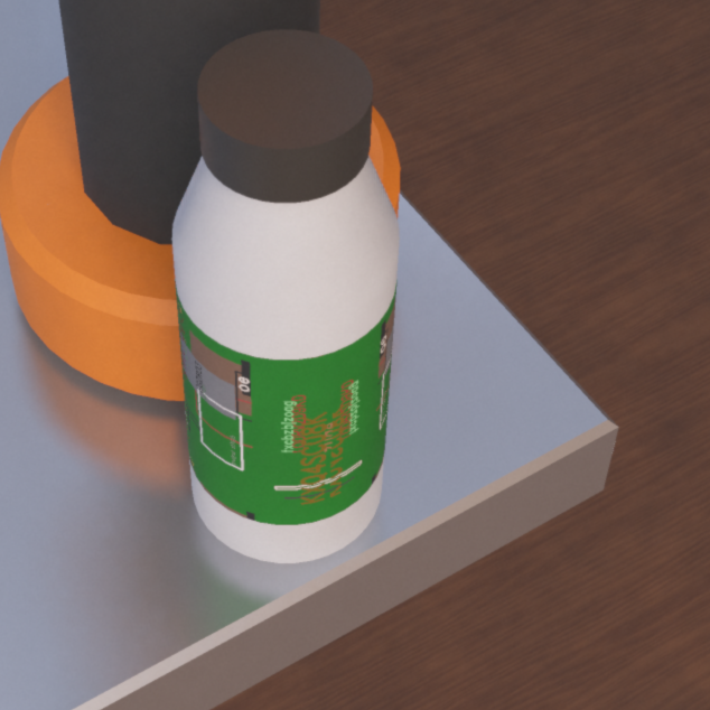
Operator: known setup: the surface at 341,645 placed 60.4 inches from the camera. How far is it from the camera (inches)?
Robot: 60.4 inches, as you mentioned.
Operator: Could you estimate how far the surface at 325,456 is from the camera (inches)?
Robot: The camera is 15.8 inches from the surface at 325,456.
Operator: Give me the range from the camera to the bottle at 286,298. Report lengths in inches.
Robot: 14.1 inches from the camera.
